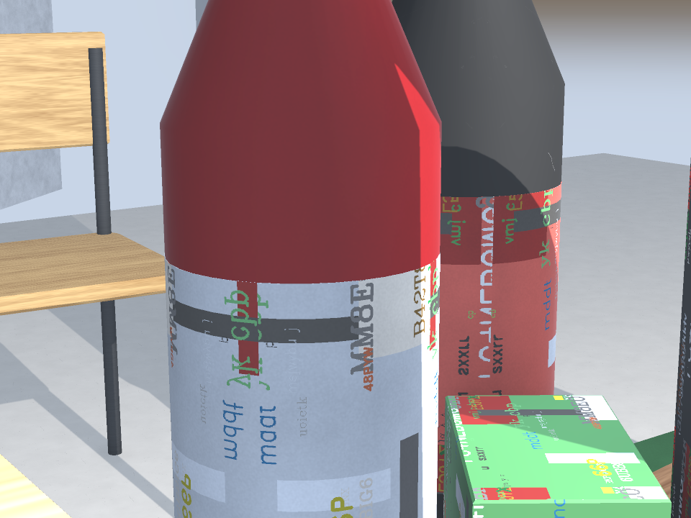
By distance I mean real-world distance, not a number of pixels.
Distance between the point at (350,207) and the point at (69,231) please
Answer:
Approximately 4541 mm.
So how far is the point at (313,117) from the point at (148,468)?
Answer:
About 2183 mm apart.
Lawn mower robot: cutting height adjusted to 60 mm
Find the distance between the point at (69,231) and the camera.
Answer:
Depth: 4705 mm.
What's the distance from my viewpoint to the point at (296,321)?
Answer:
Roughly 300 mm.
